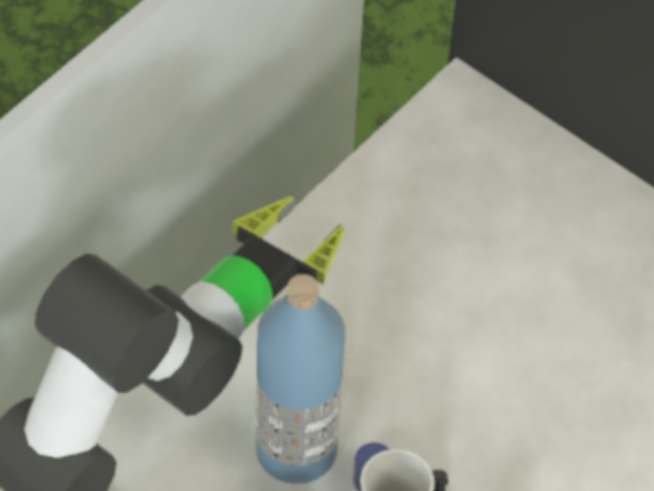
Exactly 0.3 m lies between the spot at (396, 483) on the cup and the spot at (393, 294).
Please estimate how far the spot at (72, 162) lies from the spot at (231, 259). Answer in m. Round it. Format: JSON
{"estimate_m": 0.3}

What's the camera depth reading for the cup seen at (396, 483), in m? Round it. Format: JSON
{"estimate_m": 2.5}

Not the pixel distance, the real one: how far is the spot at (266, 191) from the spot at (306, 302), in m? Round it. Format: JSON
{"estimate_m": 0.9}

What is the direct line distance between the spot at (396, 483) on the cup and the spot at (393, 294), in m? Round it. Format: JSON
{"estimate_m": 0.3}

